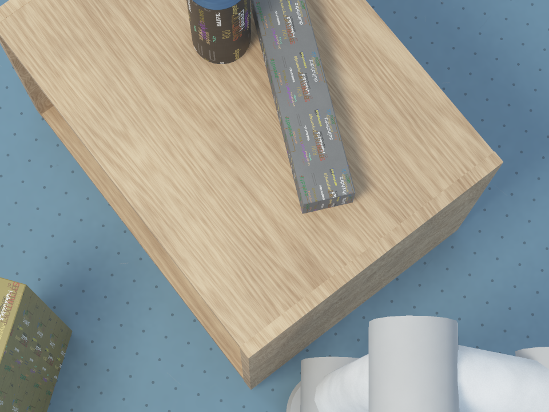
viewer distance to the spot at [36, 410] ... 50.6 in
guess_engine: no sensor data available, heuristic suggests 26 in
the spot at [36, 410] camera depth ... 50.6 in
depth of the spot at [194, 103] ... 45 in
